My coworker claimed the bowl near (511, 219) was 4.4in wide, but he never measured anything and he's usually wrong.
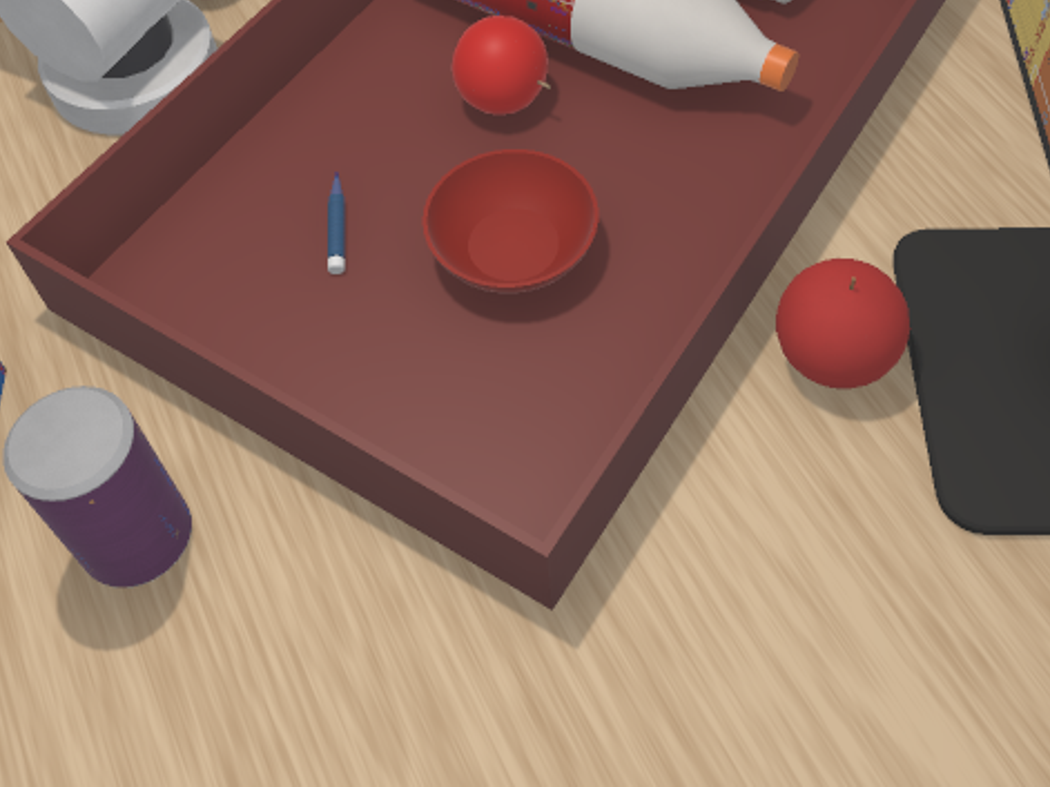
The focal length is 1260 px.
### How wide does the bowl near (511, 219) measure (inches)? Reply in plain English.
The bowl near (511, 219): about 4.5in.

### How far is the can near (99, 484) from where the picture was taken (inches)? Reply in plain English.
Around 25in.

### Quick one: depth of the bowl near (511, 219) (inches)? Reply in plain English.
About 34.3in.

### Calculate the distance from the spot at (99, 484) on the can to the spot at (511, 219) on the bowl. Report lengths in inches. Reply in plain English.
Around 13.3in, point to point.

